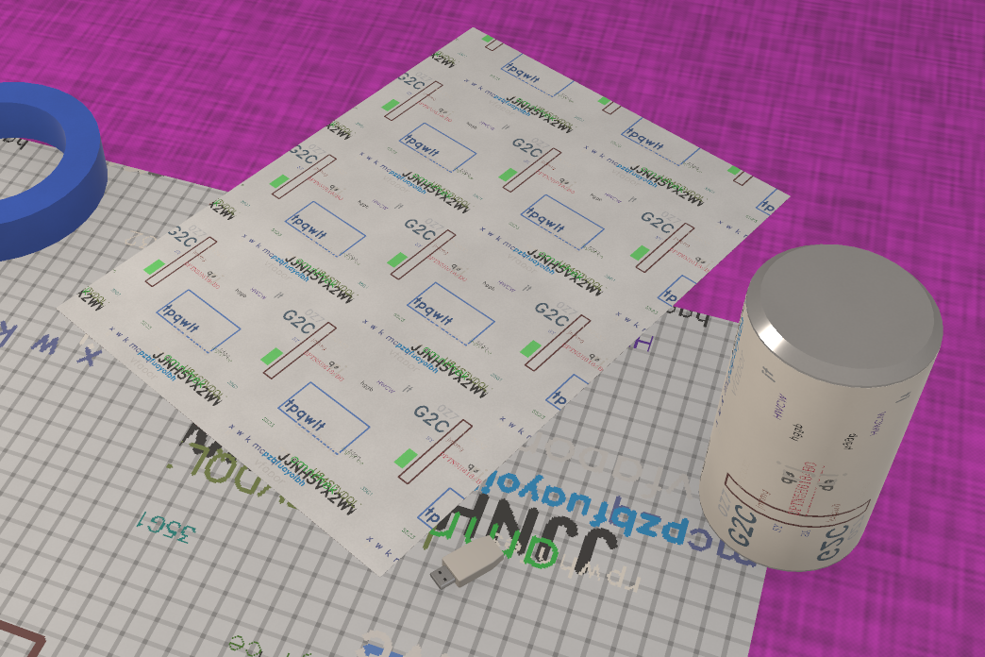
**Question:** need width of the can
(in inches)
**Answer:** approximately 2.5 inches

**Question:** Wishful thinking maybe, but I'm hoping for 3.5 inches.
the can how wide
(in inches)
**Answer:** approximately 2.5 inches

